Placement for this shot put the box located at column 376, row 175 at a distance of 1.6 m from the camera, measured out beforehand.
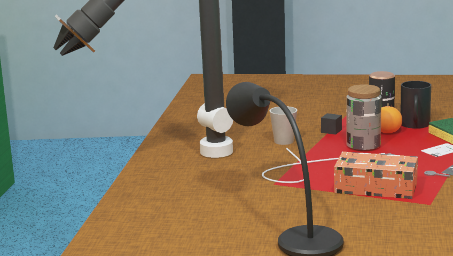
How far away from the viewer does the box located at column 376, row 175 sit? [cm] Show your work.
Depth = 160.0 cm (your figure)
There's nothing to calculate: the depth is 160.0 cm.
